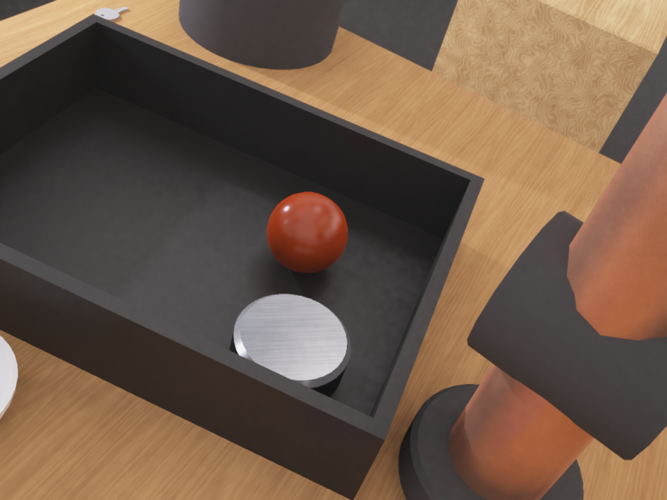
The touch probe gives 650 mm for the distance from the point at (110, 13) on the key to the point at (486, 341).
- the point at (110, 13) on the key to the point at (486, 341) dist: 650 mm
